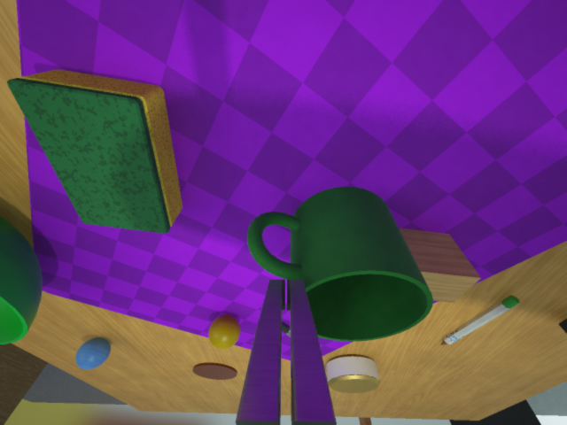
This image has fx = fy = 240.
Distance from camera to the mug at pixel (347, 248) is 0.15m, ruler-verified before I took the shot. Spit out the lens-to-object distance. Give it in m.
0.15m
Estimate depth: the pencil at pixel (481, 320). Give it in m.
0.327m
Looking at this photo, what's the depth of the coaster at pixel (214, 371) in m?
0.511m
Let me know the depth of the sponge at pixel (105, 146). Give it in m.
0.147m
